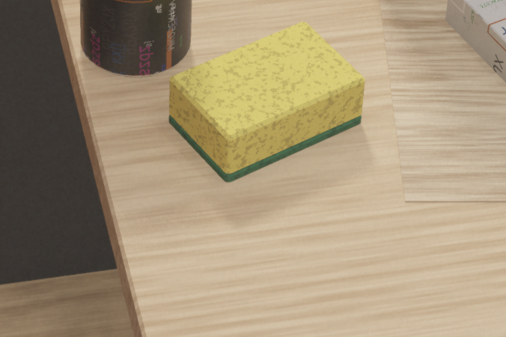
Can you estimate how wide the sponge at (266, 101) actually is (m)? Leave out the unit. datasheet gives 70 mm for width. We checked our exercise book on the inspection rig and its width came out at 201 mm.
0.07
